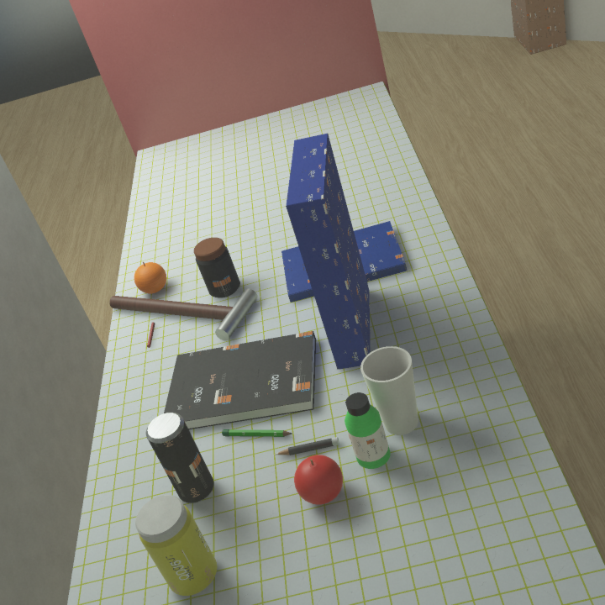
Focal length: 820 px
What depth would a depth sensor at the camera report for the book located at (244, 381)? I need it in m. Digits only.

1.292

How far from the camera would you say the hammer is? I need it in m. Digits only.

1.474

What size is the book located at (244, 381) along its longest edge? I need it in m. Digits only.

0.24

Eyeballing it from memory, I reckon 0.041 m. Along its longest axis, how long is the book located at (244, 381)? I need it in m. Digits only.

0.24

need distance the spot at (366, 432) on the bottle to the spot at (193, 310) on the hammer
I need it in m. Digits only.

0.516

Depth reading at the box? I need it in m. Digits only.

1.146

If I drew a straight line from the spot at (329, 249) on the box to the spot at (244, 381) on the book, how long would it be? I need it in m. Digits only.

0.277

